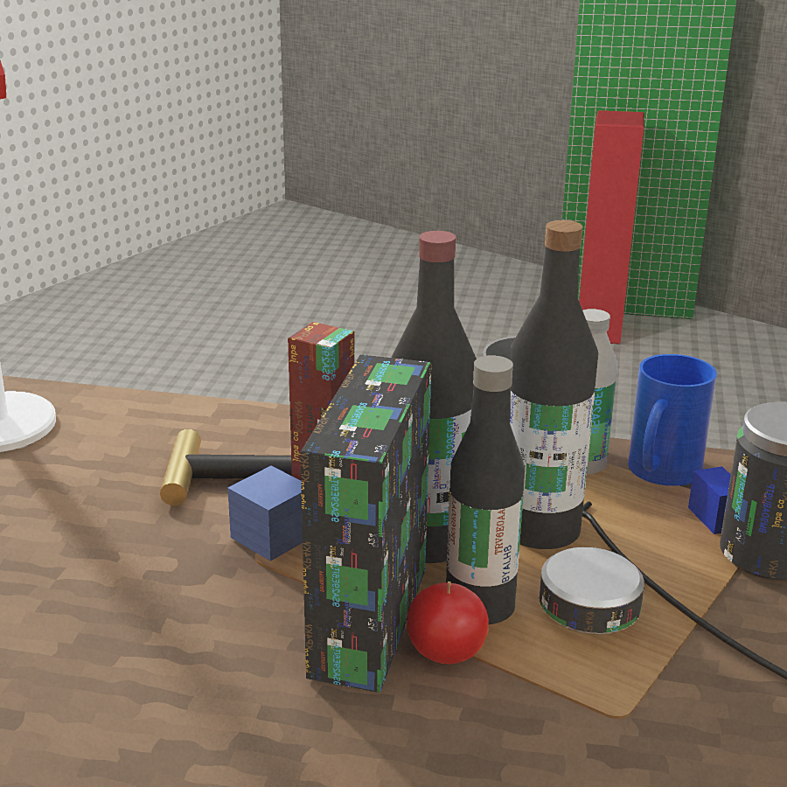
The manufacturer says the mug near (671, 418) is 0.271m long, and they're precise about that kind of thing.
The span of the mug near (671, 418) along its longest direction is 0.271m.
